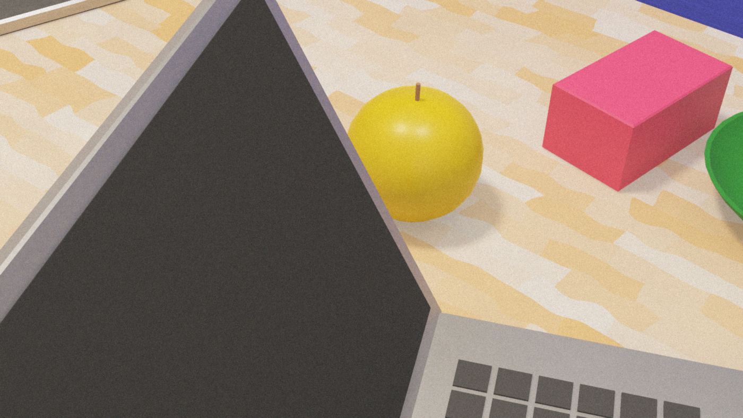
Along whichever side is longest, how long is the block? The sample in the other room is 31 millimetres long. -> 116 millimetres
